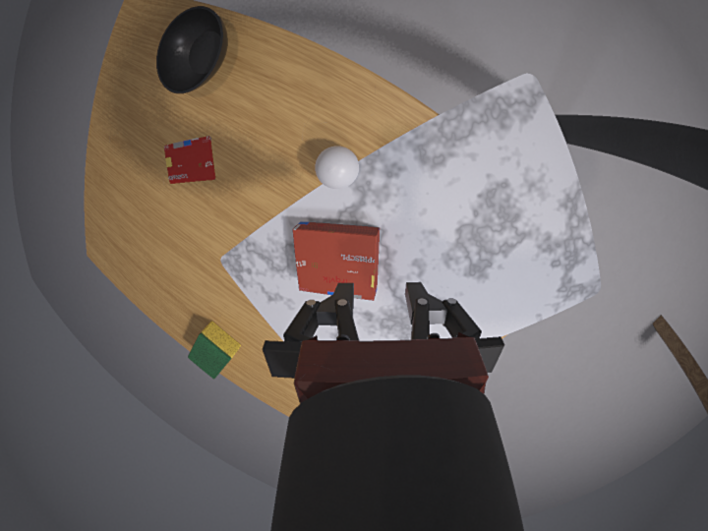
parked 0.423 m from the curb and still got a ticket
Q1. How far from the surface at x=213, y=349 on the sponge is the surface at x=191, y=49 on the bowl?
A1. 0.42 m

